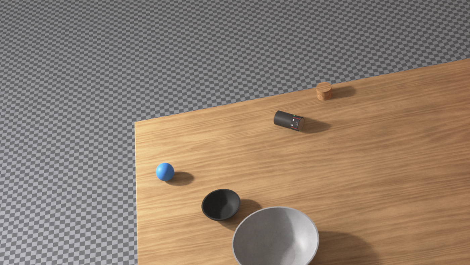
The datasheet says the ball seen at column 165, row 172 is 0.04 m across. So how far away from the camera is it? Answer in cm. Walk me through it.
Physical span ≈ 4.0 cm (your figure)
Edges: (155, 171), (174, 171)
Apparent span = 174 − 155 = 19 px
Focal length ≈ 760 px
Distance from the camera = focal length × physical span ÷ apparent span = 760 × 4.0 ÷ 19 = 160.0 cm
